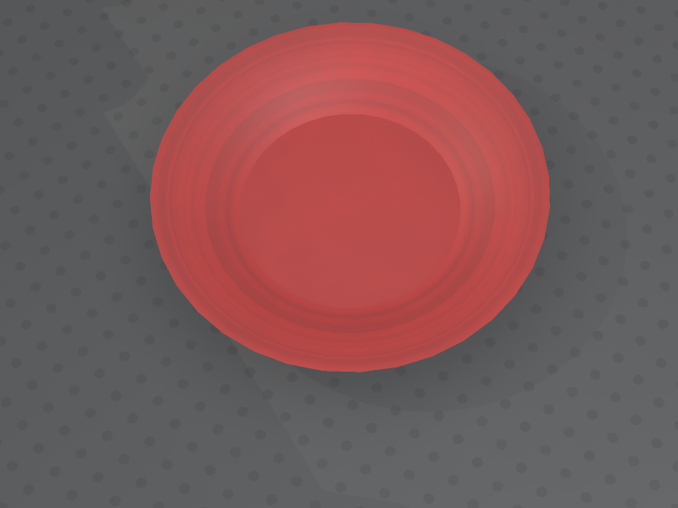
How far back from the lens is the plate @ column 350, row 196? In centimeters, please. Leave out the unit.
71.3
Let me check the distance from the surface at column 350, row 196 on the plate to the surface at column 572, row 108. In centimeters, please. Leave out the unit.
11.7
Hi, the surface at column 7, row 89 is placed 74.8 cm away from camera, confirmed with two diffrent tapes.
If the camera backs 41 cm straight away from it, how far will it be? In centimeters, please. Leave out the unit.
115.8
